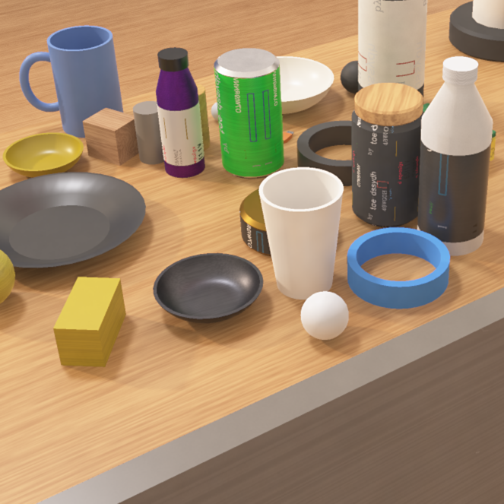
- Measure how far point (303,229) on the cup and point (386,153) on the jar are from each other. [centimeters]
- About 13.7 cm apart.
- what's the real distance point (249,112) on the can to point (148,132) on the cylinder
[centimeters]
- 12.3 cm
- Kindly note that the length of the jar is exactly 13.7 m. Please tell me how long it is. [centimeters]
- That 13.7 m doesn't fit this picture. I'd estimate 13.7 cm.
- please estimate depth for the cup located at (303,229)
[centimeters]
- 84 cm from the camera.
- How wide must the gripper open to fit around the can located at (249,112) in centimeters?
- I'd put it at 6.4 cm.
